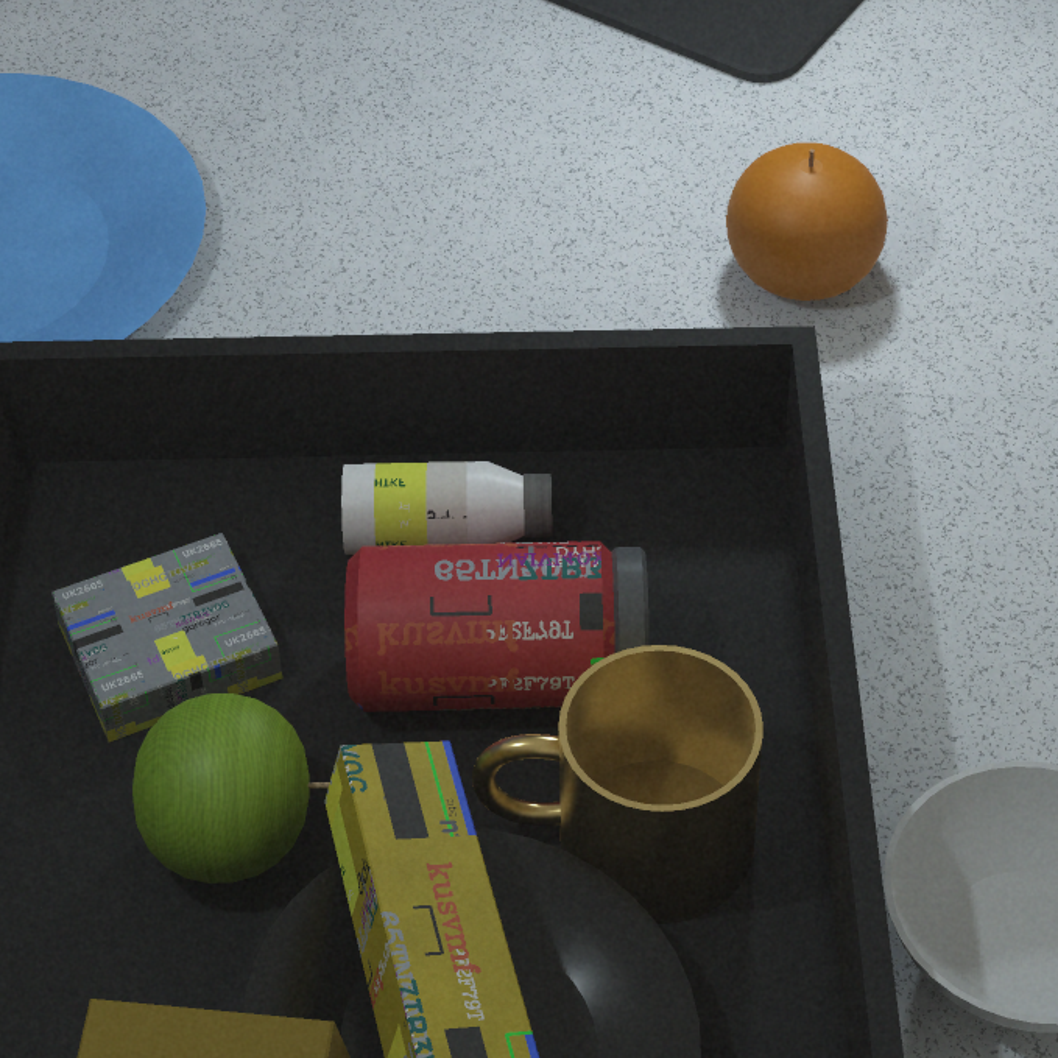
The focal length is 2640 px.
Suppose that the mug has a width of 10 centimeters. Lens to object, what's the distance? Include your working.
Actual size: about 10.0 cm (your figure)
Endpoints: (563, 708), (755, 836)
Size in the image = sqrt((755 - 563)^2 + (836 - 708)^2) = 231 px
Distance from the camera = focal length * actual size / size in the image = 2640 * 10.0 / 231 = 114.3 cm
